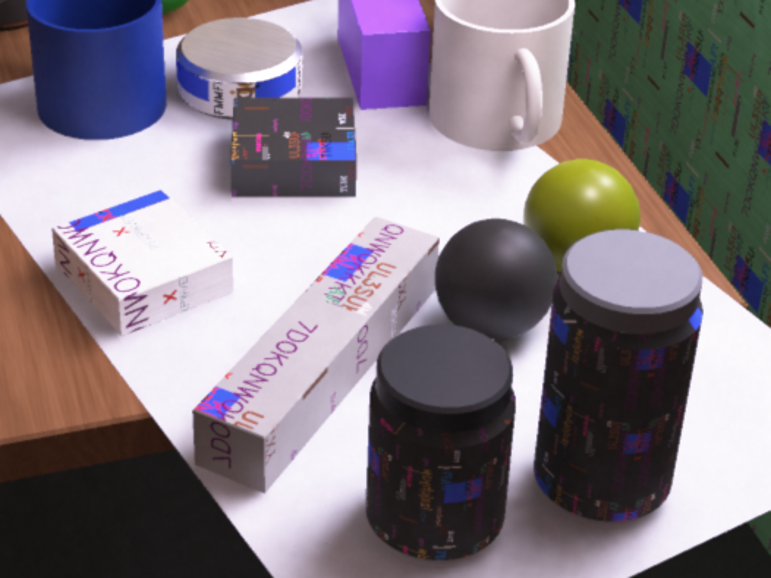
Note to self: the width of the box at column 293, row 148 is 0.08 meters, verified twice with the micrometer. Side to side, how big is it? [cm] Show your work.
Physical size ≈ 8.0 cm (your figure)
No estimate is needed, so the answer is 8.0 cm.
